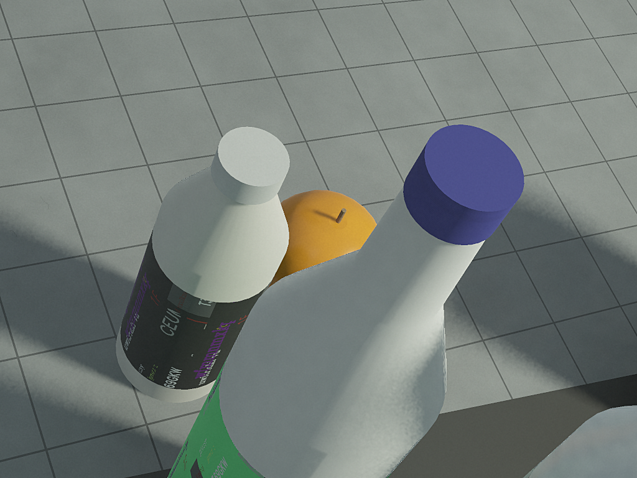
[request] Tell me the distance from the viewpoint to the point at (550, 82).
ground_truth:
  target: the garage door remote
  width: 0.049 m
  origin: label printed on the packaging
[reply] 0.821 m.
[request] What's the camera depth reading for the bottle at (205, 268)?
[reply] 0.51 m.
